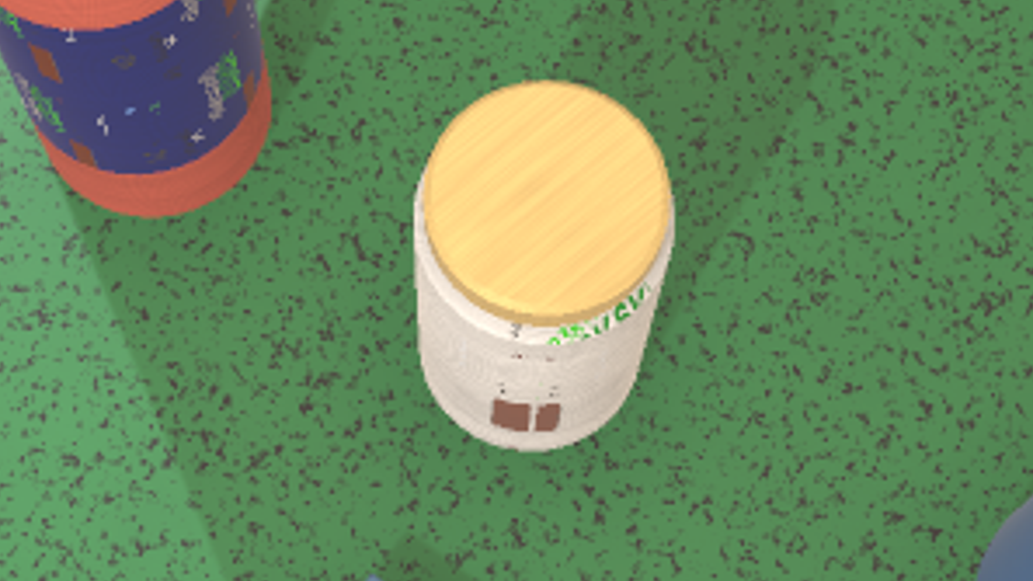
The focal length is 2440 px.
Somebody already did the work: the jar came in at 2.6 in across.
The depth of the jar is 24.6 in.
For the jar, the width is 2.6 in.
